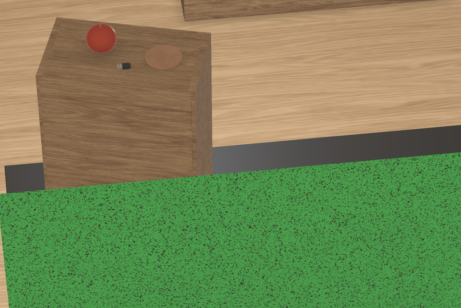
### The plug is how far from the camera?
4.91 m

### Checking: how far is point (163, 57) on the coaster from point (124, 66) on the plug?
0.1 m

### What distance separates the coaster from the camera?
4.93 m

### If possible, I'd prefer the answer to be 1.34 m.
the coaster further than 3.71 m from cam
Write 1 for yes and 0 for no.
1

